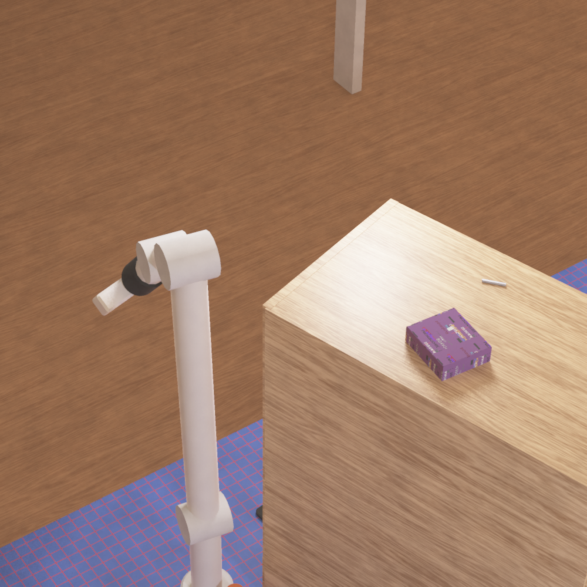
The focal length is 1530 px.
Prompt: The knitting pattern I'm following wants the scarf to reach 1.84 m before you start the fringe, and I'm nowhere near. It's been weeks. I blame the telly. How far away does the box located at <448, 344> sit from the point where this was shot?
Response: Approx. 1.96 m

